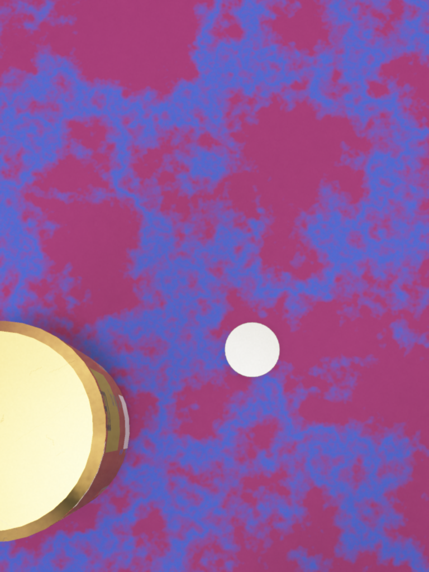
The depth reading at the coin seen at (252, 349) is 17 inches.
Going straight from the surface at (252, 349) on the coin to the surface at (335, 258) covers 2 inches.
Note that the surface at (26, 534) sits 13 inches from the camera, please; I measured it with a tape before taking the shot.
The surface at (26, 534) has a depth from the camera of 13 inches.
